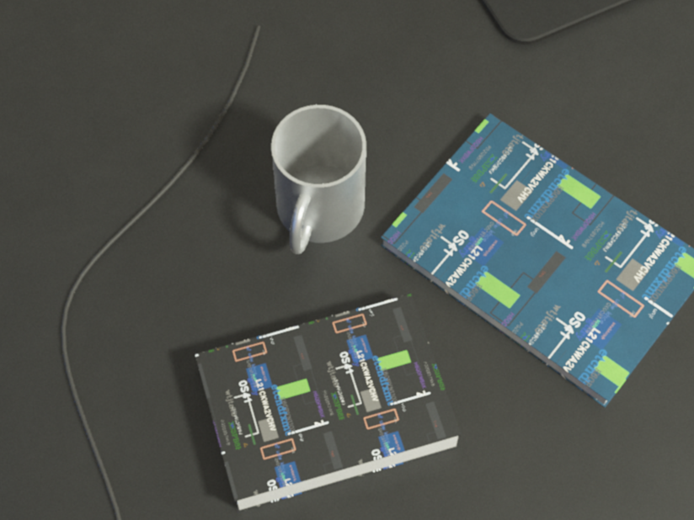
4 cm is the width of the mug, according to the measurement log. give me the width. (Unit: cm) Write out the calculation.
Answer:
Real span = 4.0 cm (given)
No estimate is needed, so the answer is 4.0 cm.
